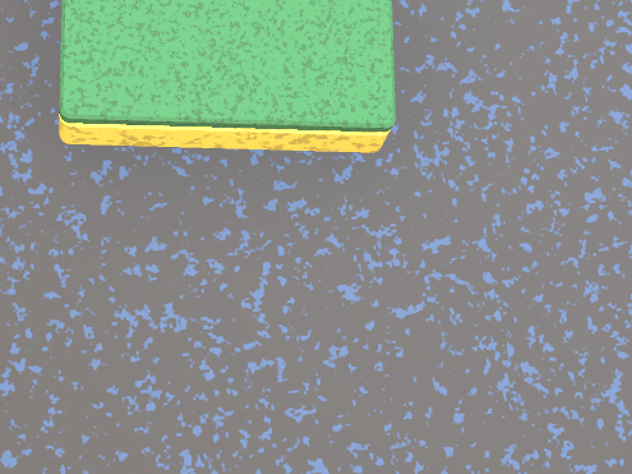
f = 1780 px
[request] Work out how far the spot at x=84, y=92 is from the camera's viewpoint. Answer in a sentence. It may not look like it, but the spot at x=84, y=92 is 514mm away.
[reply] The camera is 514mm from the spot at x=84, y=92.
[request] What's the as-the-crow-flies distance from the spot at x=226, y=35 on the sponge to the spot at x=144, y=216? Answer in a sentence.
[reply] It comes to 59mm.
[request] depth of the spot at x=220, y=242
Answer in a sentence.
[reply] That's 535mm.
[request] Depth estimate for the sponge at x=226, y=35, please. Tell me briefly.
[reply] 525mm.
